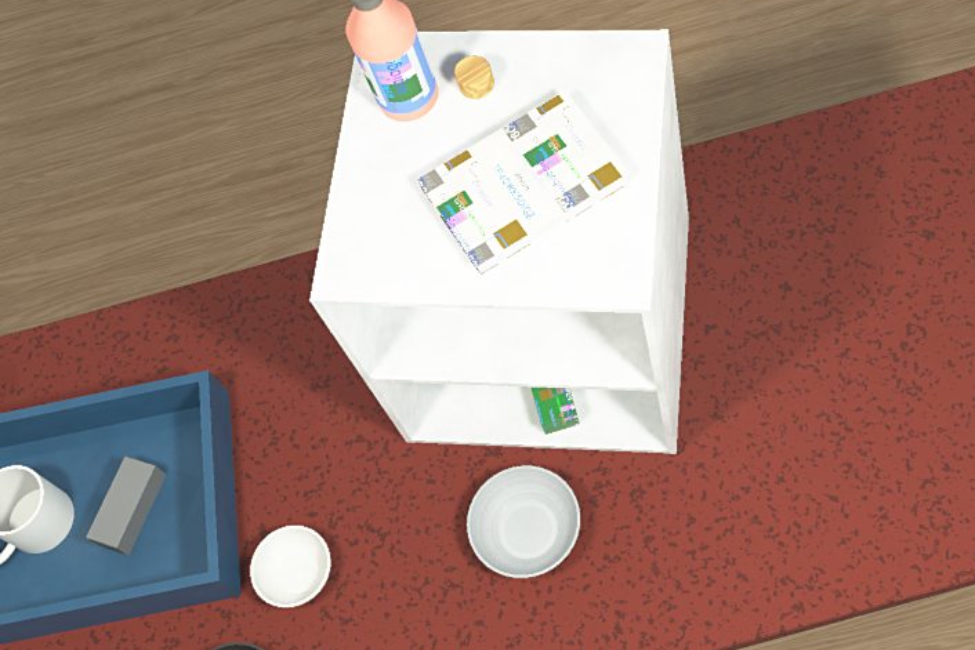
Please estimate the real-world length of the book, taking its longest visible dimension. Around 17cm
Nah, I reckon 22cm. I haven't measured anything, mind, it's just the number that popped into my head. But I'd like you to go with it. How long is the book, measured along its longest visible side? Around 17cm
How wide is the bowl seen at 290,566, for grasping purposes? Around 9cm
